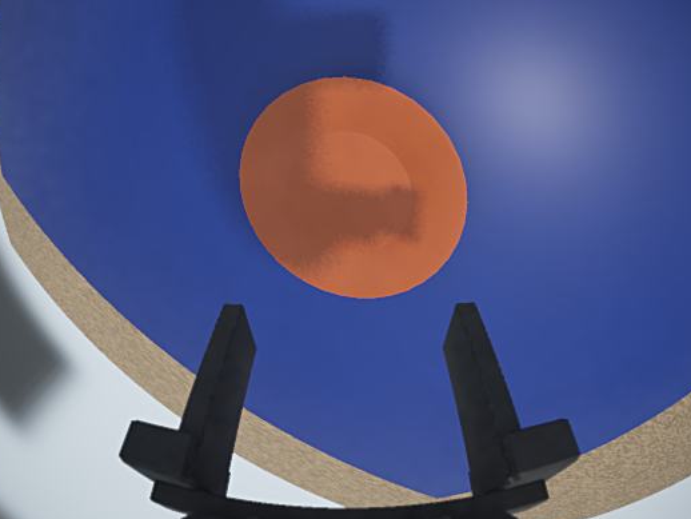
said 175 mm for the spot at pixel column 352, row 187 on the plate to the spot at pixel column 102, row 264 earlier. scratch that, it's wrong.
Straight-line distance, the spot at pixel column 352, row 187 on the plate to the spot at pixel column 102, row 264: 443 mm.
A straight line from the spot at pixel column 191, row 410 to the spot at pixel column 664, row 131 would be 273 mm long.
